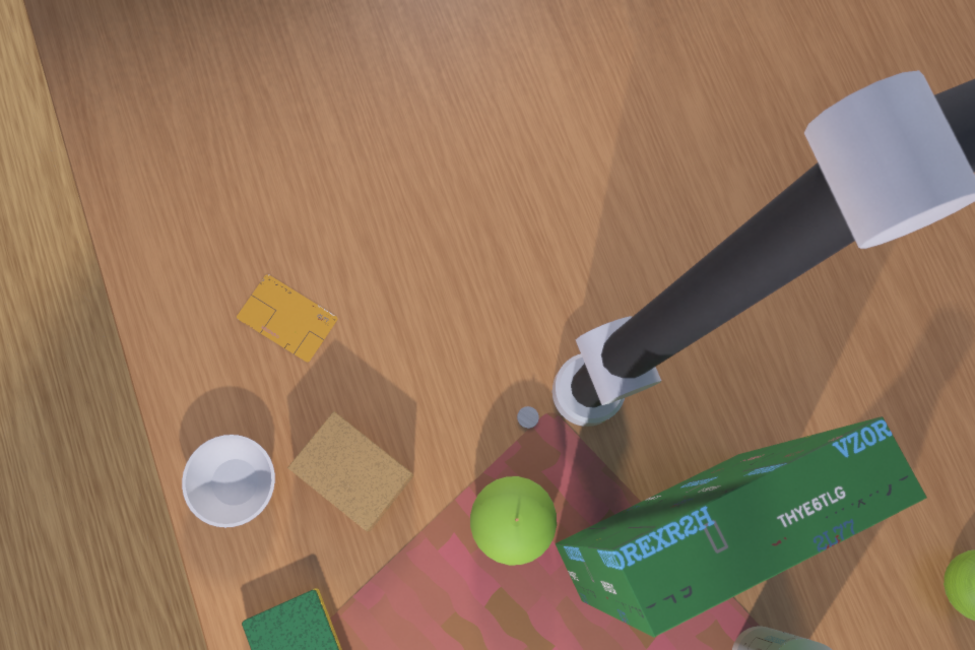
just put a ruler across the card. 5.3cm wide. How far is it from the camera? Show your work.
Physical size ≈ 5.3 cm (as stated)
Edge pixels: (272, 341), (301, 295)
Size in pixels = √((301 − 272)² + (341 − 295)²) = 54 px
Focal length ≈ 930 px
Depth = focal length × physical size / size in pixels = 930 × 5.3 / 54 = 91.3 cm
